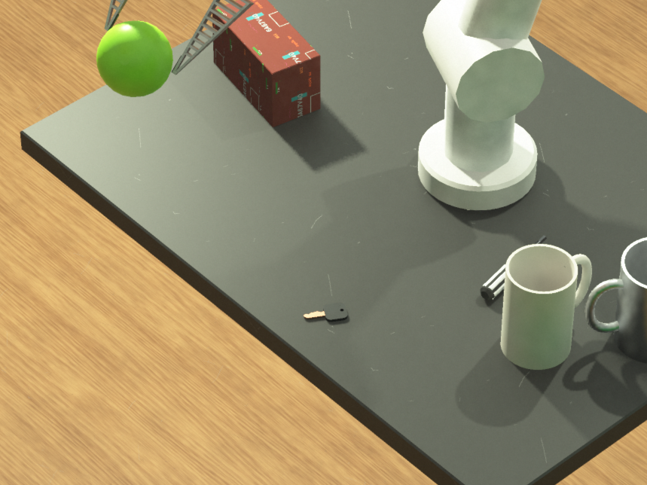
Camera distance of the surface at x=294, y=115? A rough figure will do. 3.1 m
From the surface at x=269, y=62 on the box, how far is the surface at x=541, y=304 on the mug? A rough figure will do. 0.5 m
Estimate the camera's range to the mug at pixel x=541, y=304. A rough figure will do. 2.8 m
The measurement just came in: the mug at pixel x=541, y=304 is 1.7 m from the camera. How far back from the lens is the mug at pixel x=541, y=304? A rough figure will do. 1.7 m
